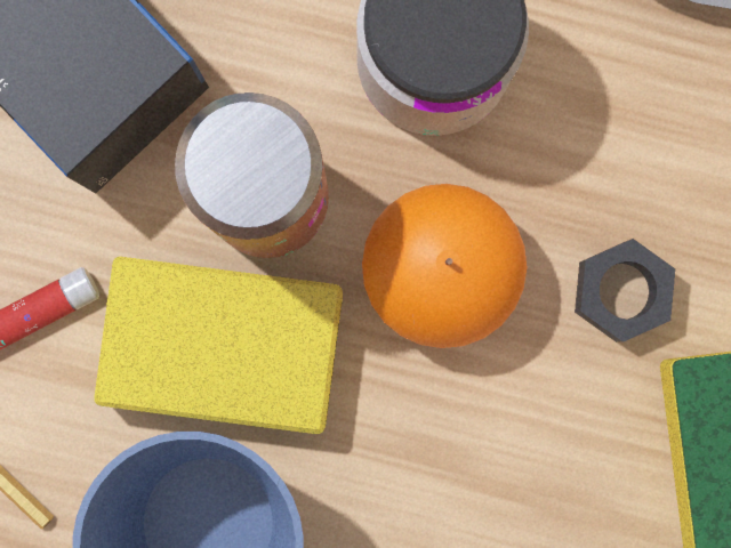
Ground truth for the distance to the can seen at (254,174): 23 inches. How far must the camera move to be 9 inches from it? 14 inches
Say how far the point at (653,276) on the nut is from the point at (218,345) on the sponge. 7 inches
